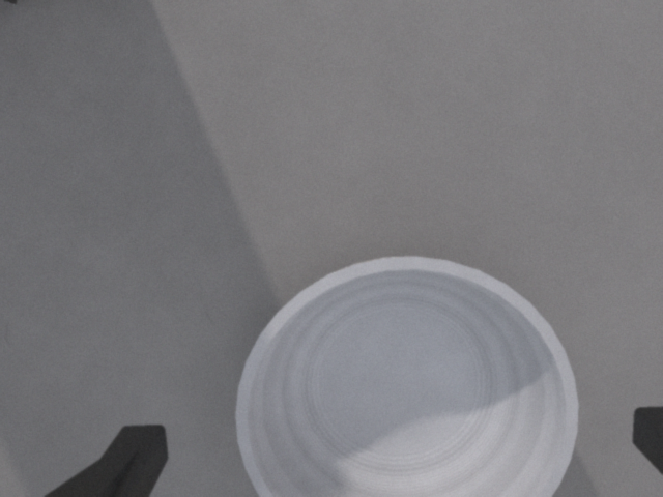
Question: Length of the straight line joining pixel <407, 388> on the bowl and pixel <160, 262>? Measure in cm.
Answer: 7.9

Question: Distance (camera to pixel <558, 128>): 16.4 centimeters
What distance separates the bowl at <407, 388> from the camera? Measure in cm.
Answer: 17.6

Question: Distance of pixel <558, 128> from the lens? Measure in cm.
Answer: 16.4

